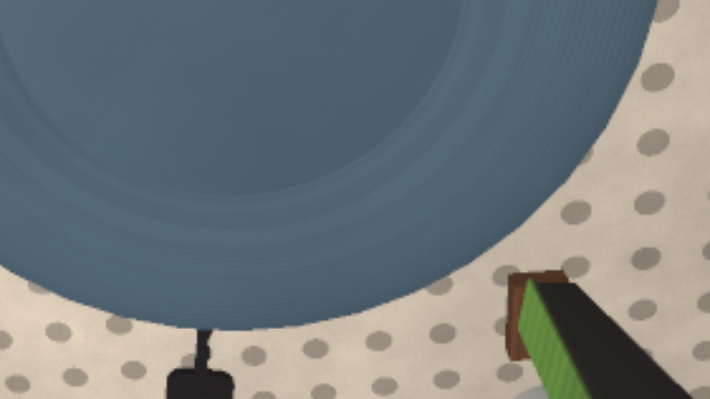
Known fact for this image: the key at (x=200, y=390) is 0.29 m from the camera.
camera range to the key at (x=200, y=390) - 0.29 m.
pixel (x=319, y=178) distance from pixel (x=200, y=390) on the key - 0.093 m.
